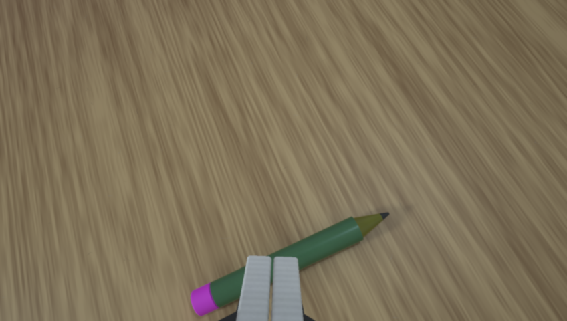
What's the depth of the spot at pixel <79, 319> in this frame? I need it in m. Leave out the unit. 0.236
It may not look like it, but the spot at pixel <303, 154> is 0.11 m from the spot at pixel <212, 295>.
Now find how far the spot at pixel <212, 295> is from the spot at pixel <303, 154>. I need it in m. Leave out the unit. 0.11
